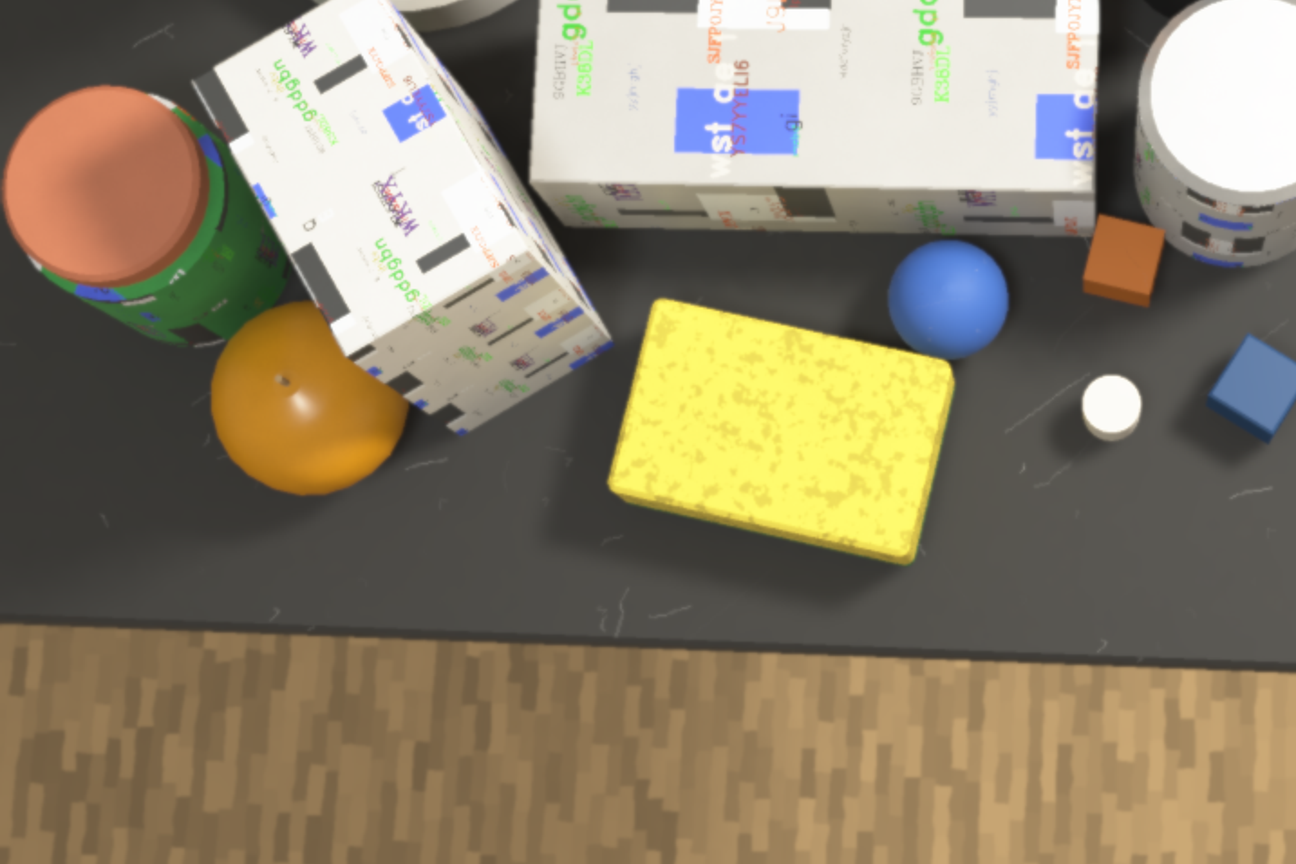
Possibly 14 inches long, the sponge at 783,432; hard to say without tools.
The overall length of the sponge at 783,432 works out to 4.3 inches.
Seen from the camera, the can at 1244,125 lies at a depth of 38.4 inches.
